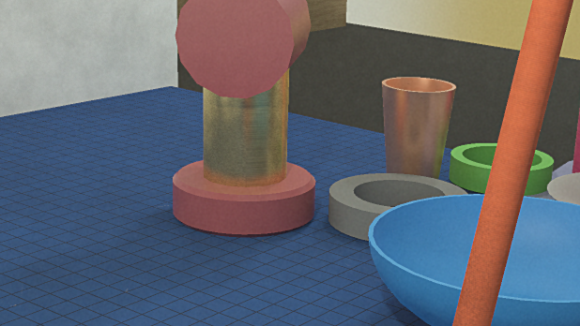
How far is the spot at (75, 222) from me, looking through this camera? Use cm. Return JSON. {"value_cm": 84}
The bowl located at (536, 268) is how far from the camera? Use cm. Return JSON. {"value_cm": 73}
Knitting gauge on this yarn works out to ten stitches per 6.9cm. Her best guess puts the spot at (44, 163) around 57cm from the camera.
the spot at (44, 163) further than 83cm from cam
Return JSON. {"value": true}
